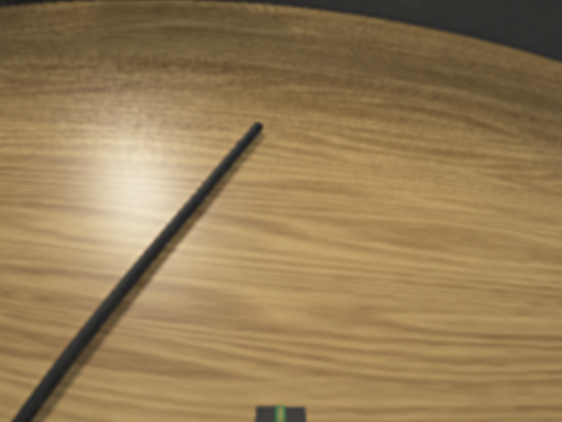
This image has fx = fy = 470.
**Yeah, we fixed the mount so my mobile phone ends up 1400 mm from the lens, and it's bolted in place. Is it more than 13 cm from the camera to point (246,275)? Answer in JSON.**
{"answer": true}

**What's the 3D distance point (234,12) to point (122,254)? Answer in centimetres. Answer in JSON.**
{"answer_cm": 22.6}

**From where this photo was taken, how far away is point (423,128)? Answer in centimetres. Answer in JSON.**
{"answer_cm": 23.2}

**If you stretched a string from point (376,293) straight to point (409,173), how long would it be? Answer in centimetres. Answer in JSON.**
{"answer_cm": 7}

